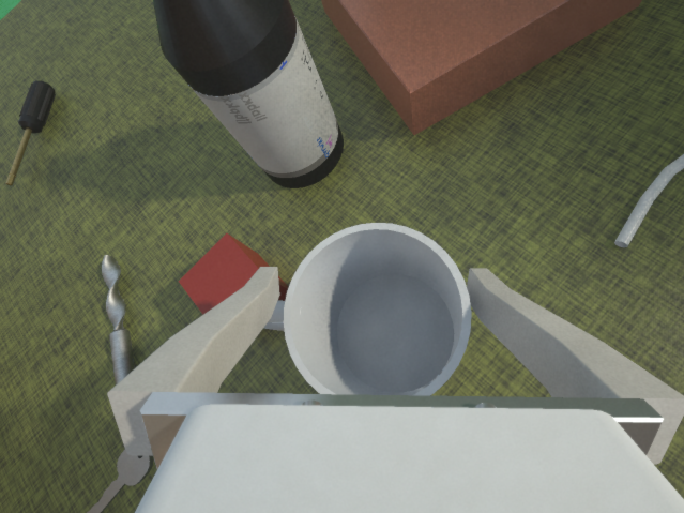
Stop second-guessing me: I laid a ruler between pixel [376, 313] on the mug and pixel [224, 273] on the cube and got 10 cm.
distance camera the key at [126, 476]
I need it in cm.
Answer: It's 24 cm away.
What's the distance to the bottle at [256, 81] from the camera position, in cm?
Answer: It's 18.2 cm away.
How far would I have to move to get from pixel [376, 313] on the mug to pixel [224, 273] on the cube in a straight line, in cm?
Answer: Straight line: 10 cm.
